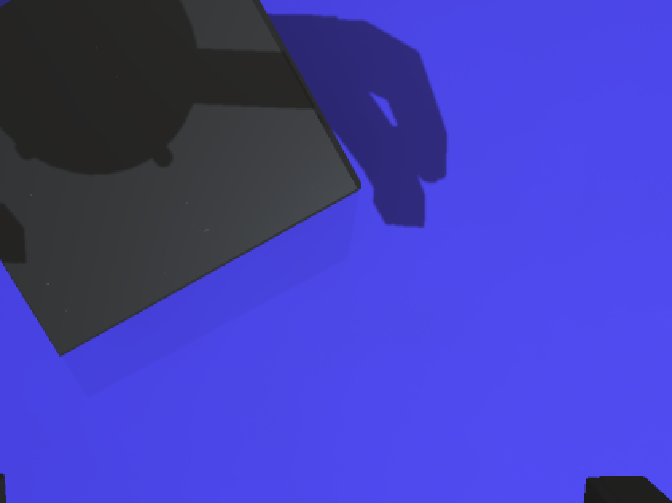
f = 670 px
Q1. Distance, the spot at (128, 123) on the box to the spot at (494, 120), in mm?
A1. 114 millimetres

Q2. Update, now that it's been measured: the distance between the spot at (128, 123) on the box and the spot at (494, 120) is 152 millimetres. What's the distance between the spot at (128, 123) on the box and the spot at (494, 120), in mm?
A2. 152 millimetres

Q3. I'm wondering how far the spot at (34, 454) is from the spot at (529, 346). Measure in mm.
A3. 244 millimetres

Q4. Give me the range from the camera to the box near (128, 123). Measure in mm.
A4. 251 millimetres

